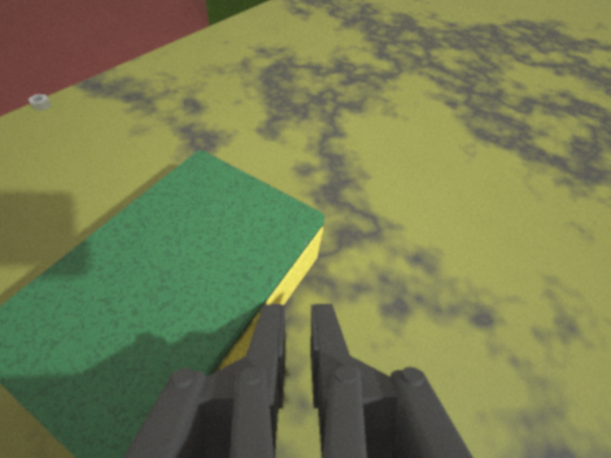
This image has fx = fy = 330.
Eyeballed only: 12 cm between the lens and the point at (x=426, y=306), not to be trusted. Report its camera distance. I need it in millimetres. About 150 mm.
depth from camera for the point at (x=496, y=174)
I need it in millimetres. About 205 mm.
